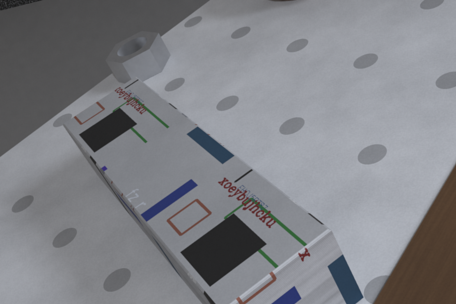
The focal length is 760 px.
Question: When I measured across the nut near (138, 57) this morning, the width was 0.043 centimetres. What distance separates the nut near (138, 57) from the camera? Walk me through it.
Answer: 0.043 centimetres can't be right, so I'll go by the picture.
Physical size ≈ 3.6 cm
Opposite edges: (112, 71), (164, 44)
Size in the image = √((164 − 112)² + (71 − 44)²) = 59 px
Distance from the camera = focal length × physical size ÷ size in the image = 760 × 3.6 ÷ 59 = 46.4 cm
